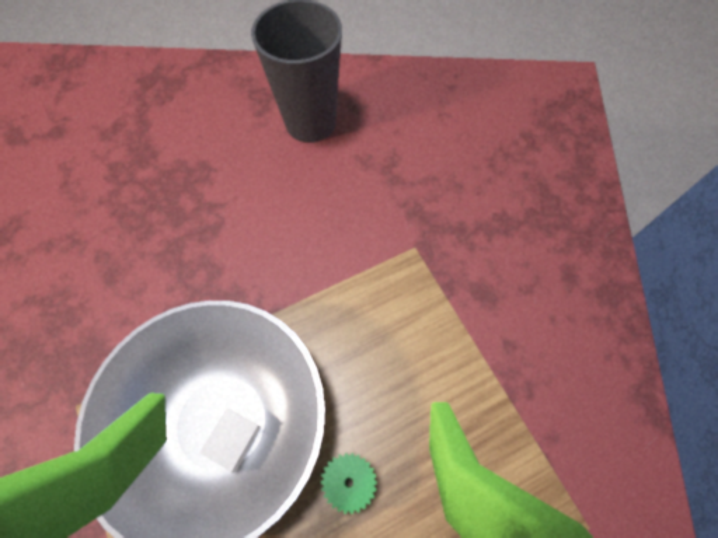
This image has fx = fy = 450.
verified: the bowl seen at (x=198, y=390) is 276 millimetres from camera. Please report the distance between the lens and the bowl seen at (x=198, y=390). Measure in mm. 276 millimetres
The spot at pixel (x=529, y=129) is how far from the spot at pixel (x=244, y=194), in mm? approximately 228 millimetres
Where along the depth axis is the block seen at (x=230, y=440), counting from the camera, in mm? approximately 253 millimetres
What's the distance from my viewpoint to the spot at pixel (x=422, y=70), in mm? approximately 386 millimetres
